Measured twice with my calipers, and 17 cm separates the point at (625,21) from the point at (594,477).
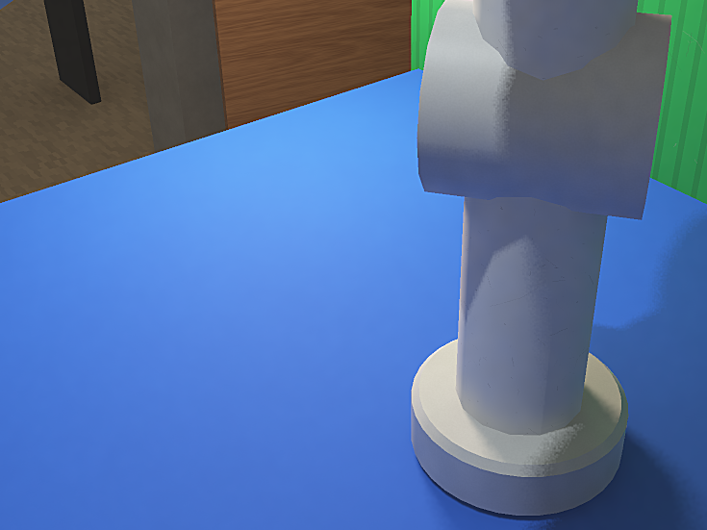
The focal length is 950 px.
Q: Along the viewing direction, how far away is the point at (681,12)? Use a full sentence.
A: In camera coordinates, the point at (681,12) has a depth of 50.9 cm.
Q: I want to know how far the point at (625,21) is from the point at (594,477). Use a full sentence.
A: The 3D distance between the point at (625,21) and the point at (594,477) comes to 17 cm.
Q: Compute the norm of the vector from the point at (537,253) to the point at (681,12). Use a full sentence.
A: A string stretched from the point at (537,253) to the point at (681,12) would measure 26.6 cm.
